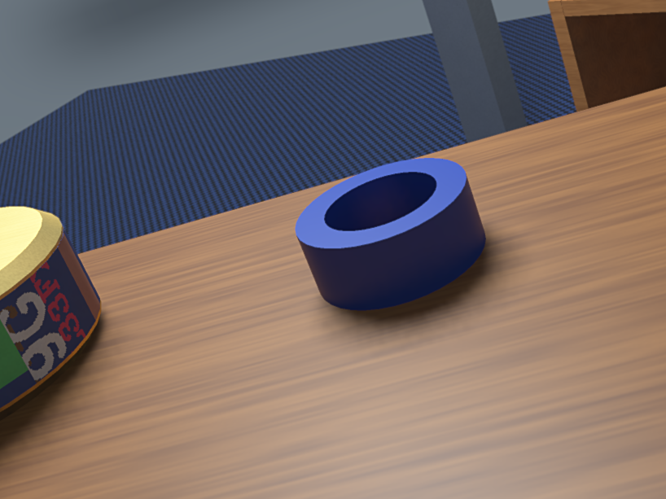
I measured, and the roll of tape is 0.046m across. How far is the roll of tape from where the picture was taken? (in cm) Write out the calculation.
True span = 4.6 cm (given)
Edges: (308, 262), (476, 206)
Span in pixels = √((476 − 308)² + (262 − 206)²) = 177 px
Focal length ≈ 1010 px
Distance from the camera = focal length × true span ÷ span in pixels = 1010 × 4.6 ÷ 177 = 26.2 cm
